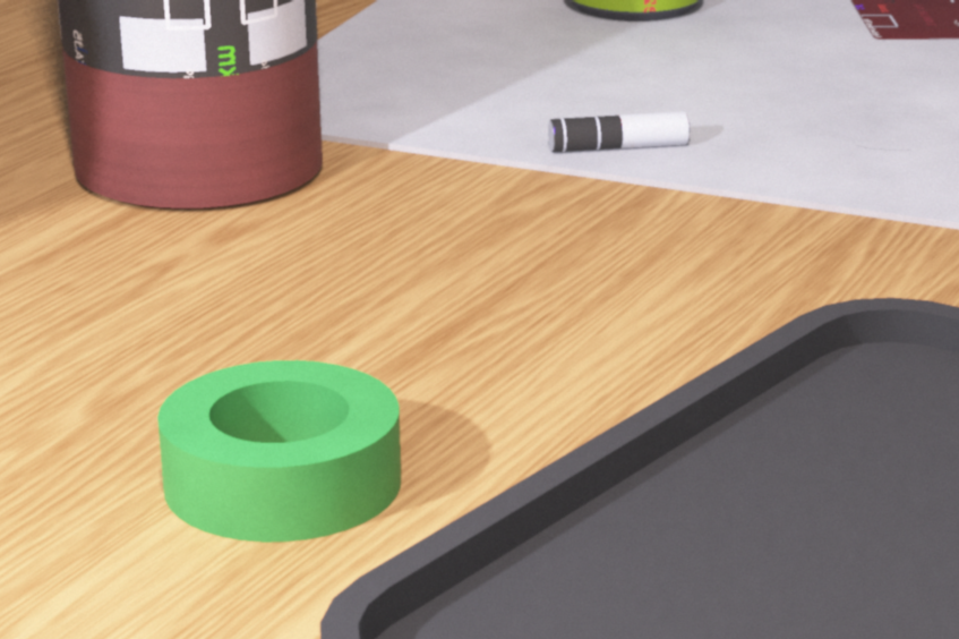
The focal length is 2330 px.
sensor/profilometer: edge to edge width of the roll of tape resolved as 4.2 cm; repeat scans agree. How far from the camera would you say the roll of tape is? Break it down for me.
True span ≈ 4.2 cm, as given
Opposite edges: (161, 455), (400, 446)
Apparent span = √((400 - 161)² + (455 - 446)²) = 239 px
Distance from the camera = focal length · true span / apparent span = 2330 · 4.2 / 239 = 40.9 cm
